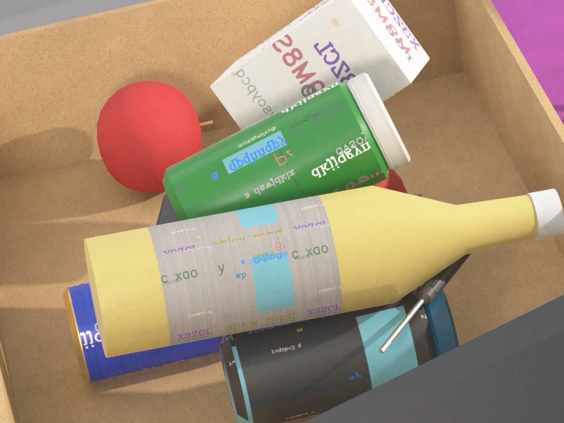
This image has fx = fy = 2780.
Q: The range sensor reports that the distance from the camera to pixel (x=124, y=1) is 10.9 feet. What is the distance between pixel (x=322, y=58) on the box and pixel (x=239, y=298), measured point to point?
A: 0.7 feet
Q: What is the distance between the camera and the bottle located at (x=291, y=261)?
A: 4.8 feet
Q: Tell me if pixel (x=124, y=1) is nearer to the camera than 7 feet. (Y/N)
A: N
